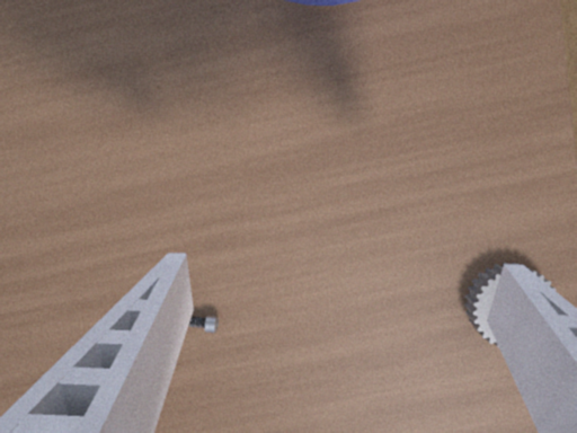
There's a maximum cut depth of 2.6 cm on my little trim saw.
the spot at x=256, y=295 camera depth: 19.3 cm
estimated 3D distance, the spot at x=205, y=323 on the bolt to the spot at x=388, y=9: 14.9 cm
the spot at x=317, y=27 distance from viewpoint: 17.4 cm
